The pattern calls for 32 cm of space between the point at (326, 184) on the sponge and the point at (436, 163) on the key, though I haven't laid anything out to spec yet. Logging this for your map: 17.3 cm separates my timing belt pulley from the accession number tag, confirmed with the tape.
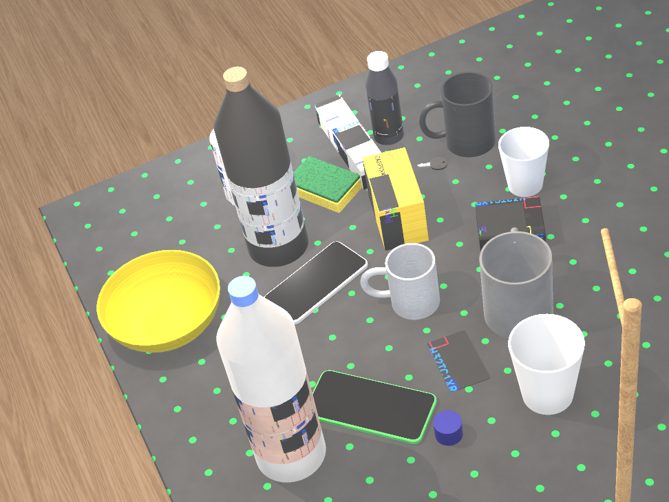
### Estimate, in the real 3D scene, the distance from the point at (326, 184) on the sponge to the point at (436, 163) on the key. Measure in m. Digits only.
0.17

